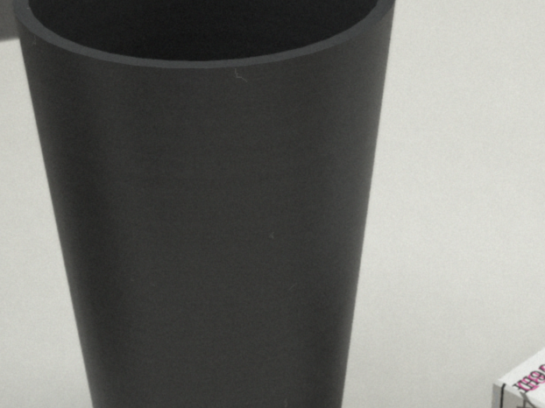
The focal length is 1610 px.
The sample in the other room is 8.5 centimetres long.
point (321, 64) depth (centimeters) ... 28.2
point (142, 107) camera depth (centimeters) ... 28
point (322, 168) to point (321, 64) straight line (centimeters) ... 2.3
